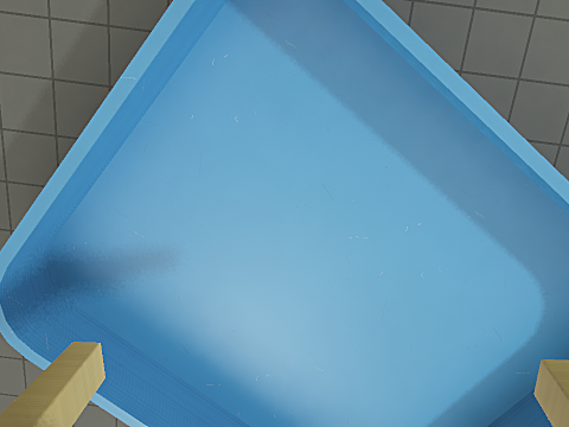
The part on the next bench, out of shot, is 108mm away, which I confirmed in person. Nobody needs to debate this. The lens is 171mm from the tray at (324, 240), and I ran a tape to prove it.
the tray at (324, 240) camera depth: 171mm.
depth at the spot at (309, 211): 168mm.
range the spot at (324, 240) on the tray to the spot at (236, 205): 34mm.
